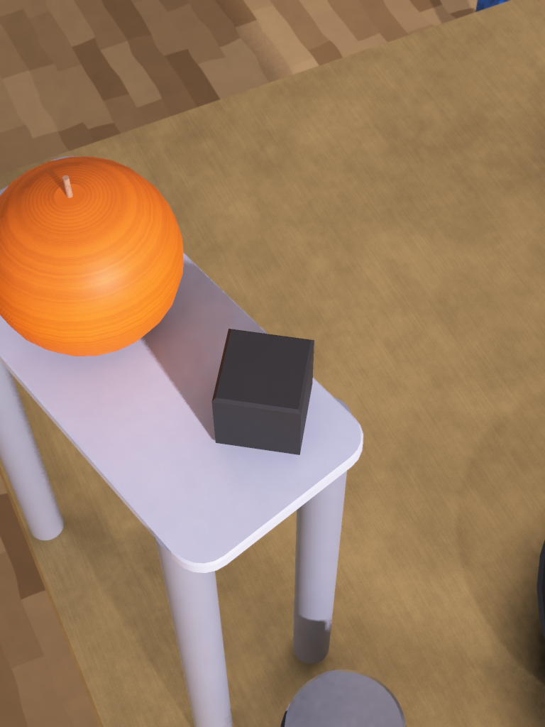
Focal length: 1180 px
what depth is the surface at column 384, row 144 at 95.5 centimetres.
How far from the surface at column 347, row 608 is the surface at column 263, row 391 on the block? 31.8 centimetres.
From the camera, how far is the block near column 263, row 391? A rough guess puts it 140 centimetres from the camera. 46 centimetres.
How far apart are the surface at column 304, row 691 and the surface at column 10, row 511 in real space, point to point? 110.9 centimetres.
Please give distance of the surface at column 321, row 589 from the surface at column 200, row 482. 17 centimetres.
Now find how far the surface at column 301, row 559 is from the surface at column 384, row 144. 45.7 centimetres.
